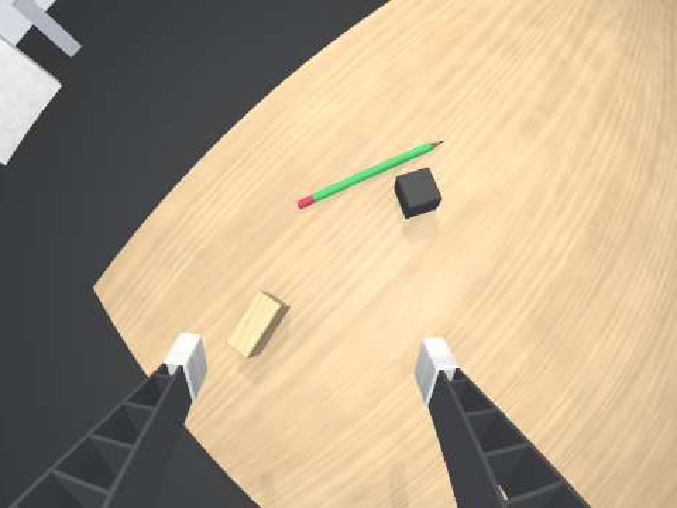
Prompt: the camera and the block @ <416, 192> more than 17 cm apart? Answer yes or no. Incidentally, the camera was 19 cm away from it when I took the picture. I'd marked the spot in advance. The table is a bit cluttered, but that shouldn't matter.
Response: Yes.

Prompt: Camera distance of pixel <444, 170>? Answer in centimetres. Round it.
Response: 21 cm.

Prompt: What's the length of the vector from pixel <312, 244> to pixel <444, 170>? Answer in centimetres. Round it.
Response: 11 cm.

